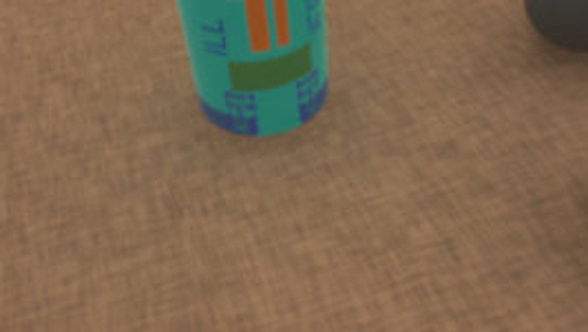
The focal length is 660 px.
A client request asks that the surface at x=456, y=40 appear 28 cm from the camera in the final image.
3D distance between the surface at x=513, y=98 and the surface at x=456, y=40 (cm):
5.1
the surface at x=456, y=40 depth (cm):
35.9
